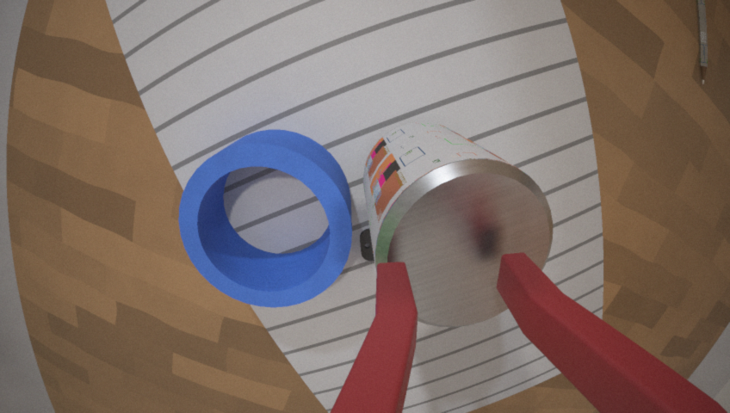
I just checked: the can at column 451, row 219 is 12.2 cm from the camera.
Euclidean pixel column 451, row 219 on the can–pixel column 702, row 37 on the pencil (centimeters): 32
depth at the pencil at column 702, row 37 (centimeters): 18.7
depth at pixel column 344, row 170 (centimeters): 22.7
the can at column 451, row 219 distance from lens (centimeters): 12.2
